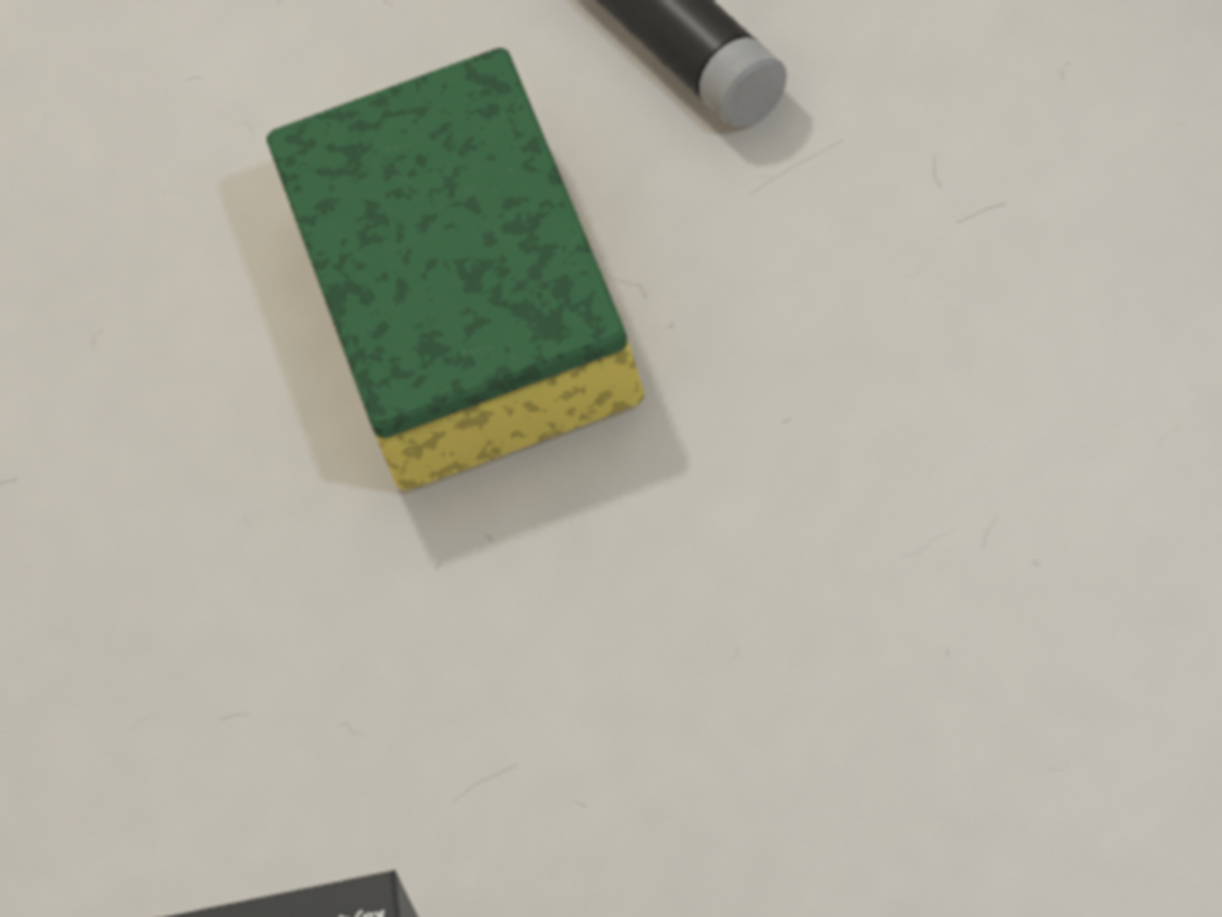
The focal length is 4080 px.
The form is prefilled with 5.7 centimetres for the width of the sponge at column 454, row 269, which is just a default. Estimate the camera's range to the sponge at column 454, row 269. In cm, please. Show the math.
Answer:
Physical size ≈ 5.7 cm
Edge pixels: (329, 314), (578, 221)
Size in pixels = √((578 - 329)² + (314 - 221)²) = 266 px
Depth = focal length · physical size / size in pixels = 4080 · 5.7 / 266 = 87.4 cm
